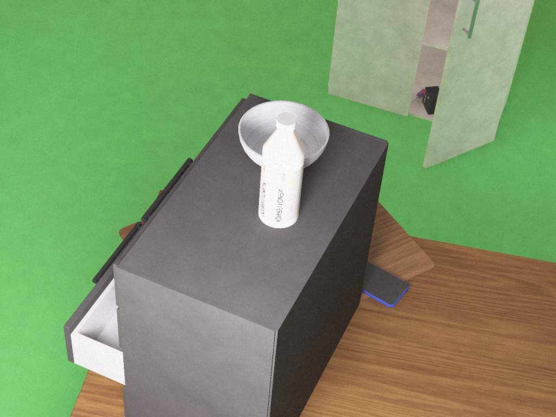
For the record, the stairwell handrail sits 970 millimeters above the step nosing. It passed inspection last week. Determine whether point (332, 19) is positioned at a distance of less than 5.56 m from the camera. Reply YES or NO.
YES
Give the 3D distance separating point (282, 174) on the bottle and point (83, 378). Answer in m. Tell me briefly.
Close to 1.37 m.
